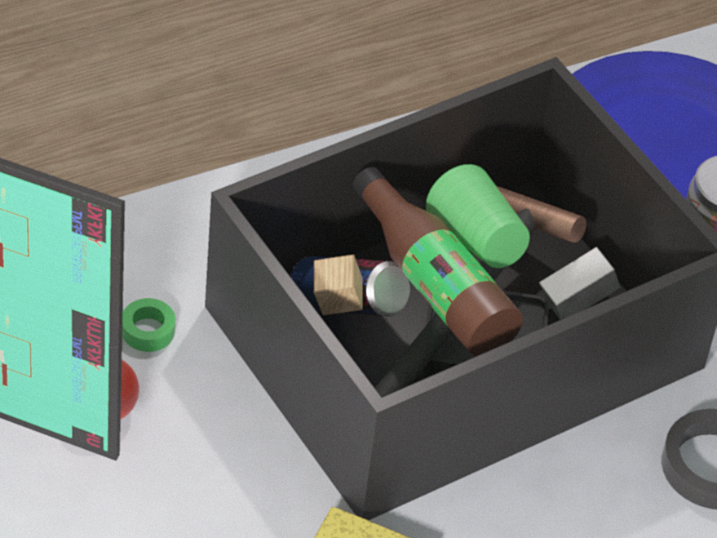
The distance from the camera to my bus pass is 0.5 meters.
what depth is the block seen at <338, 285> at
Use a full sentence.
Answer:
Seen from the camera, the block seen at <338, 285> lies at a depth of 2.5 meters.
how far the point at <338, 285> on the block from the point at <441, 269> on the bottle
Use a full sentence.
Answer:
The Euclidean distance from the point at <338, 285> on the block to the point at <441, 269> on the bottle measures 0.1 meters.
